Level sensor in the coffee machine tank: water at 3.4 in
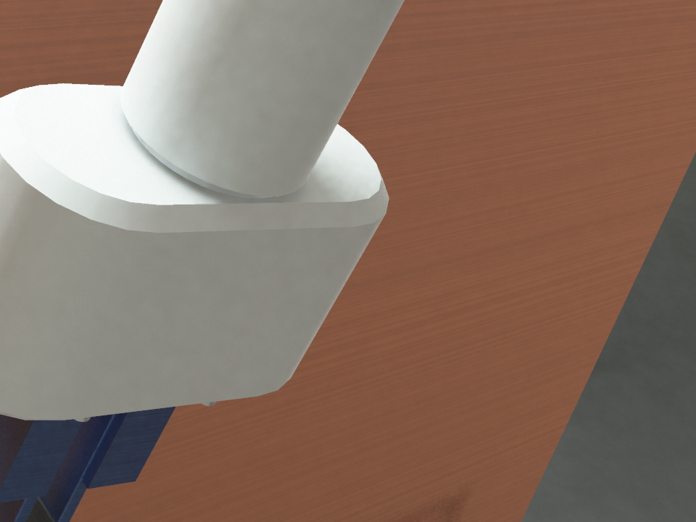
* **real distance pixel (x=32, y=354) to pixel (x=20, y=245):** 0.9 in
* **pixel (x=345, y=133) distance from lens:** 15.1 in
